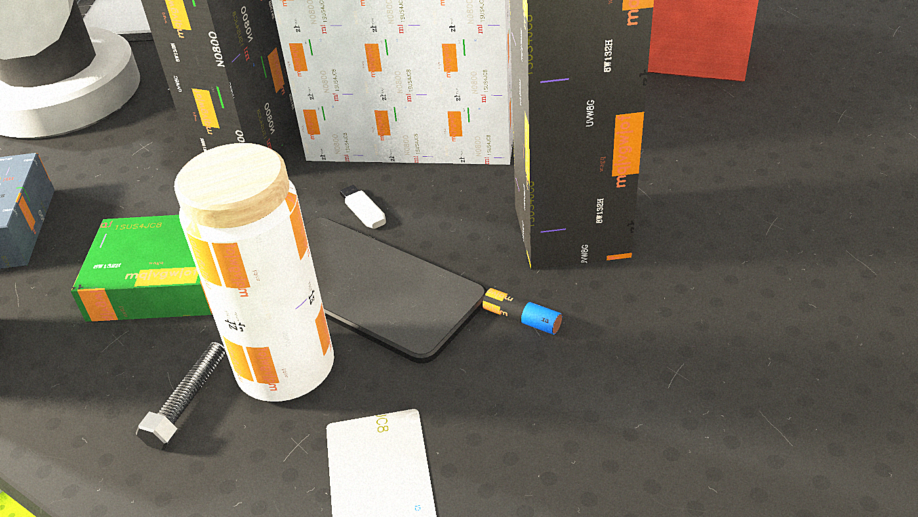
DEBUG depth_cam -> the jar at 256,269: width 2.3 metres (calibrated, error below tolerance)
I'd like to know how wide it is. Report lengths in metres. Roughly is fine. Roughly 0.06 metres. The 2.3 metres figure must have the wrong number or unit.
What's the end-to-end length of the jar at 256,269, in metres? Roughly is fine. Estimated 0.15 metres.
